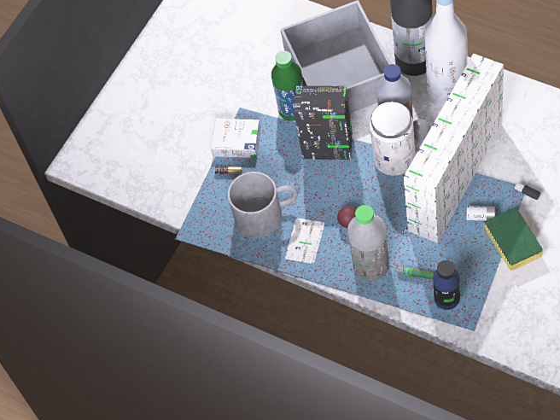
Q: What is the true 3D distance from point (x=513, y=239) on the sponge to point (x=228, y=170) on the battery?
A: roughly 0.54 metres
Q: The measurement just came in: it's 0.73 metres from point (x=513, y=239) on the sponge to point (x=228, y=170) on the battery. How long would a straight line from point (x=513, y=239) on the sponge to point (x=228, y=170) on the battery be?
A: 0.73 metres
